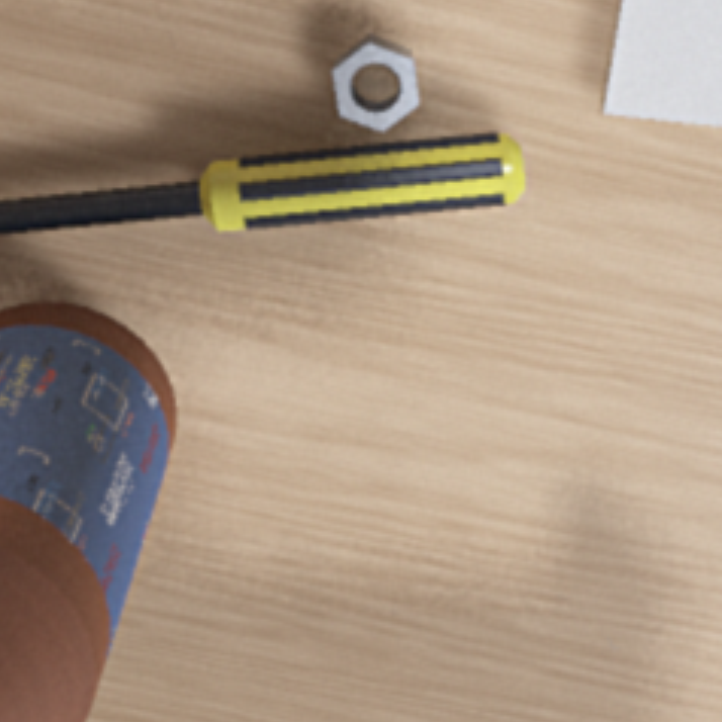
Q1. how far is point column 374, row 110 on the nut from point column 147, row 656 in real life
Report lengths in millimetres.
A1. Roughly 181 millimetres.

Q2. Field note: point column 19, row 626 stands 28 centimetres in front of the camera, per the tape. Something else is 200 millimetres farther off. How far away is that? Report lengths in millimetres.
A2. 480 millimetres.

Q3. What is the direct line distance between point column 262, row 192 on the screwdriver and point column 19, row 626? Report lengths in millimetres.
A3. Roughly 118 millimetres.

